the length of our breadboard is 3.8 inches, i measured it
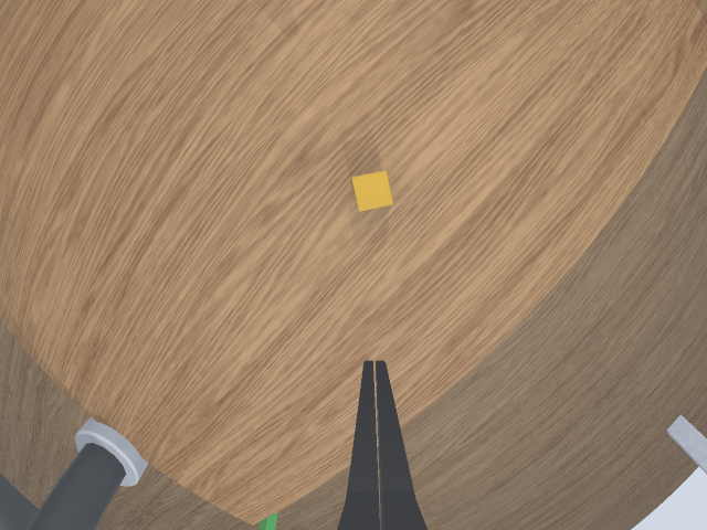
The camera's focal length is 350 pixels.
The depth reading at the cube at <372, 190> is 8 inches.
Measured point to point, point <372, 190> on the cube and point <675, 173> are 73 inches apart.
